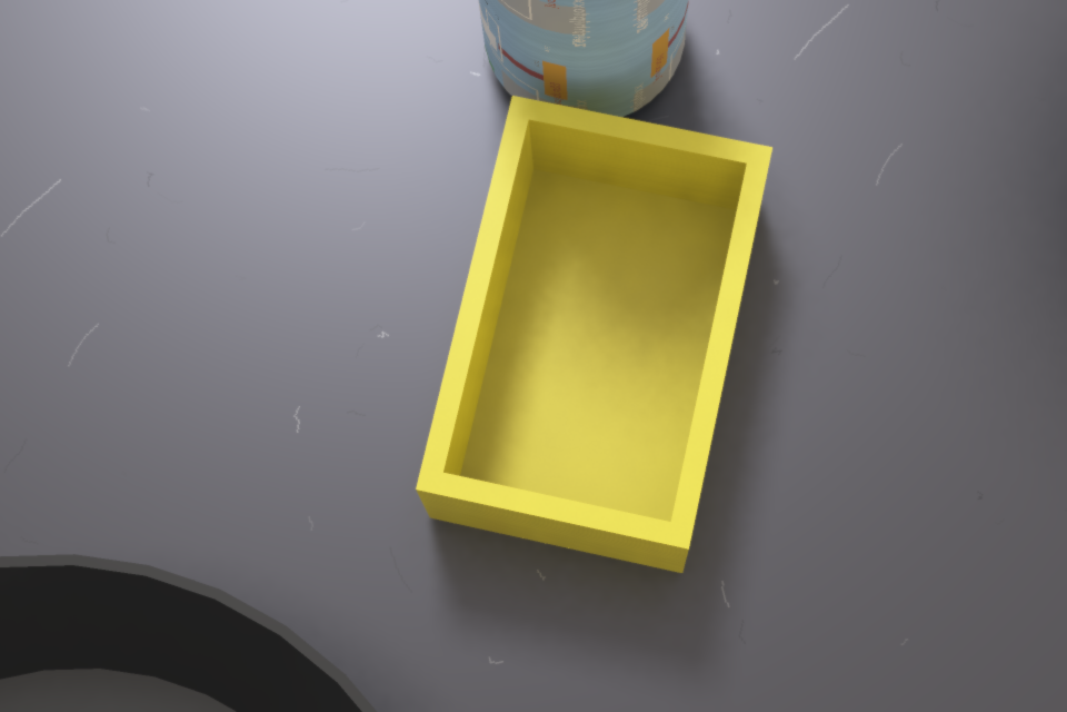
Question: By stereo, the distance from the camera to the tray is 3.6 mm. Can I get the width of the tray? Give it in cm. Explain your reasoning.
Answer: 3.6 mm can't be right, so I'll go by the picture.
Distance from the camera ~ 55.0 cm
Edges: (461, 302), (727, 360)
Span in pixels = sqrt((727 - 461)**2 + (360 - 302)**2) = 272 px
Focal length ~ 1970 px
Real span = distance from the camera * span in pixels / focal length = 55.0 * 272 / 1970 = 7.6 cm
